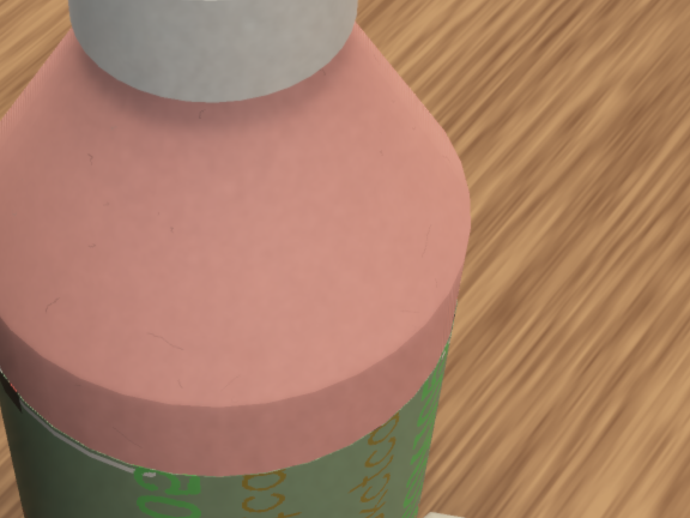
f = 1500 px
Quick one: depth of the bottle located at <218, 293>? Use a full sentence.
The bottle located at <218, 293> sits 15.7 cm from the camera.
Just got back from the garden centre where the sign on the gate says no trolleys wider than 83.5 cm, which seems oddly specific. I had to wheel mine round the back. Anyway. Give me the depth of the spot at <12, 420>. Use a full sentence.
The distance between the lens and the spot at <12, 420> is 18.7 cm.
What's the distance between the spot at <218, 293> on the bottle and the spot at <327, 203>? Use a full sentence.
Between the spot at <218, 293> on the bottle and the spot at <327, 203>, the distance is 1.5 cm.
